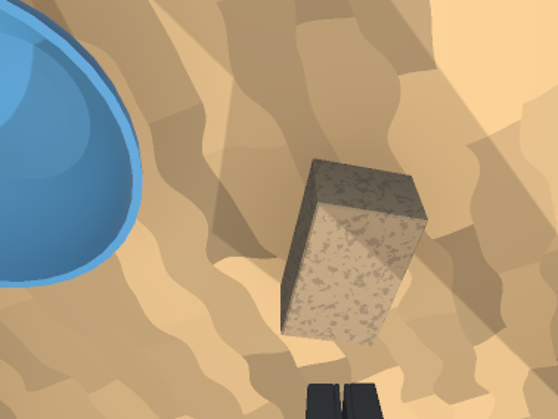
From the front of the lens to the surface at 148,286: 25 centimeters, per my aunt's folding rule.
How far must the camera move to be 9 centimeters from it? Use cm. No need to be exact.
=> 16 centimeters
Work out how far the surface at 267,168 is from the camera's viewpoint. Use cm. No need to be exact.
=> ~22 centimeters
